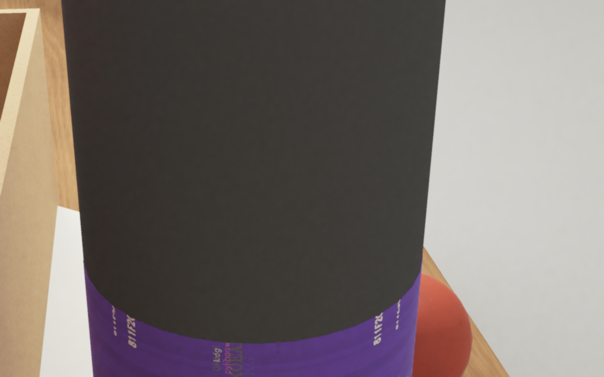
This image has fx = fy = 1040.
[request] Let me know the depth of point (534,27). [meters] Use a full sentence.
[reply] Along the camera's viewing axis, point (534,27) is 3.087 metres out.
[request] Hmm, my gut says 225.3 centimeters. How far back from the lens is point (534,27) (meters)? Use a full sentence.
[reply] Seen from the camera, point (534,27) lies at a depth of 3.087 metres.
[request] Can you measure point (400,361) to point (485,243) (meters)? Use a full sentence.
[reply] Measured point to point, point (400,361) and point (485,243) are 1.723 metres apart.
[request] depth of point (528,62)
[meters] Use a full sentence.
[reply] Relative to the camera, point (528,62) sits at a depth of 2.818 metres.
